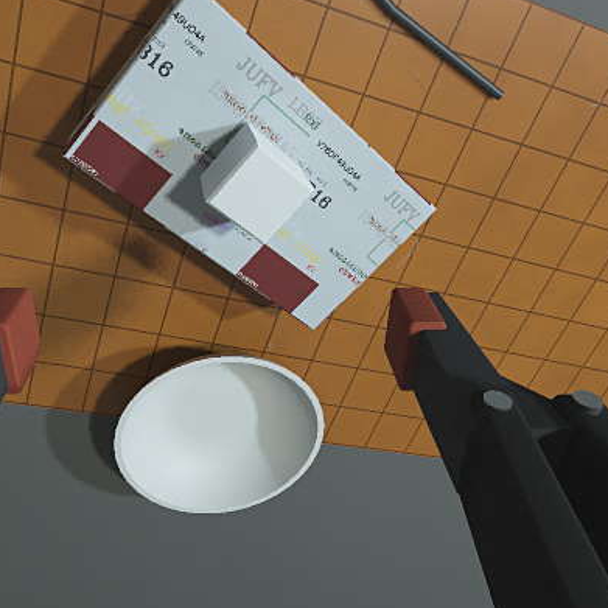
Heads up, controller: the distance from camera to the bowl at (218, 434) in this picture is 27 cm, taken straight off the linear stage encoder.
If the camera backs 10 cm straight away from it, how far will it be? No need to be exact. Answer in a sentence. That comes to 37 cm.
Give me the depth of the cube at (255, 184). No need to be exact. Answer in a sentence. It's 16 cm away.
